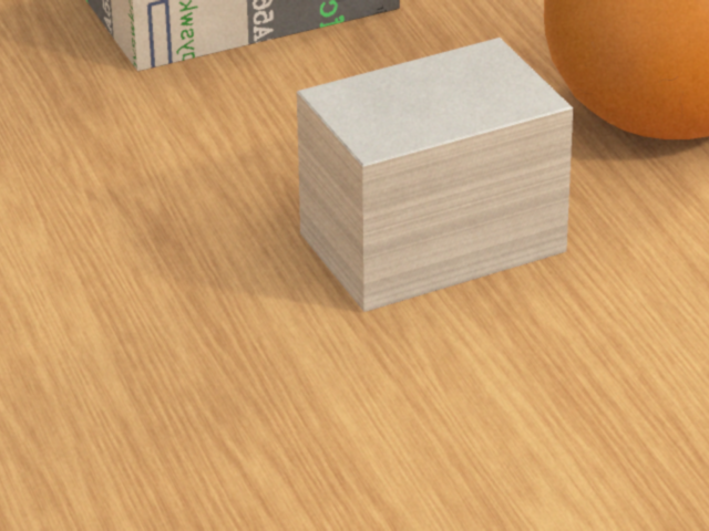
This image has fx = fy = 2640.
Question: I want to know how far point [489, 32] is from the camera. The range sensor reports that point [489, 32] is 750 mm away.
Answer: It's 750 mm, as stated.

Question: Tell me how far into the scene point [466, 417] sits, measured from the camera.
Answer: The depth is 610 mm.

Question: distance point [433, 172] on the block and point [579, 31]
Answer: Straight line: 71 mm.

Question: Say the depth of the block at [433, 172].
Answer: 628 mm.

